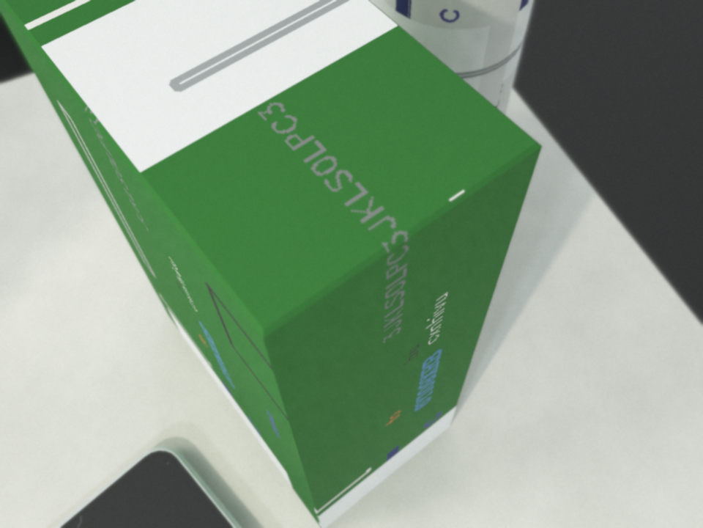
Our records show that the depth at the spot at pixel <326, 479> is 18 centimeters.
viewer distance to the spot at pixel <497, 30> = 21 centimeters.
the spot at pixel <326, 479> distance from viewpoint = 18 centimeters.
